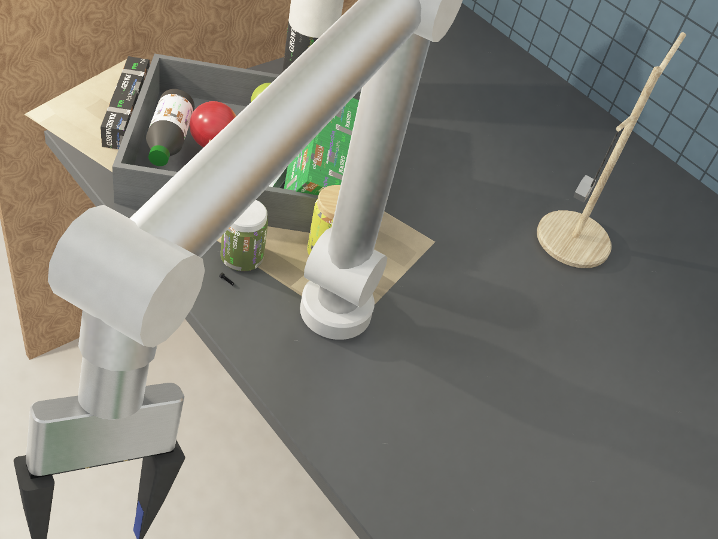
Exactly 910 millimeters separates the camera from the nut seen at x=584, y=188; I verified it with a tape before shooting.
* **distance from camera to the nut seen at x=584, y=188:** 910 millimeters.
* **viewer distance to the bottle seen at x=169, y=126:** 962 millimeters.
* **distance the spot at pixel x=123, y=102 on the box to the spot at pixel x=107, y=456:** 605 millimeters.
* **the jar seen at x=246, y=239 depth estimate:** 894 millimeters.
